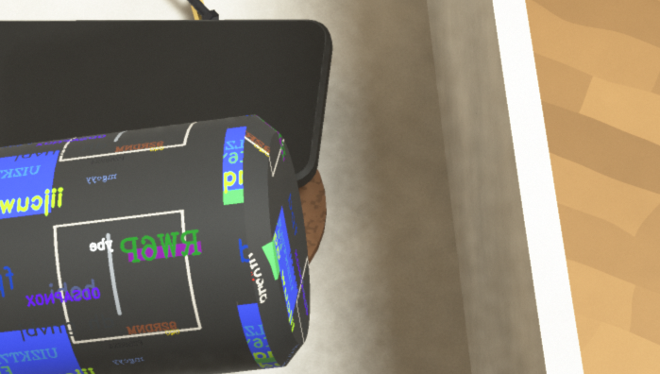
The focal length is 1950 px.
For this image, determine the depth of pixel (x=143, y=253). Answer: 550mm
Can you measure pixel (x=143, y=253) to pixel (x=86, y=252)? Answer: 16mm
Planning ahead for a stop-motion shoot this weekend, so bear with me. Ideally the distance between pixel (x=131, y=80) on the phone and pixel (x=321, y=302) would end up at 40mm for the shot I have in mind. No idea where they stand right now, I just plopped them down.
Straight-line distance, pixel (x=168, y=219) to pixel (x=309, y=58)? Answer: 188mm
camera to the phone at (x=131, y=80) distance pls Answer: 732mm
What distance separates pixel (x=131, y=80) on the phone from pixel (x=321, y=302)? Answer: 113mm
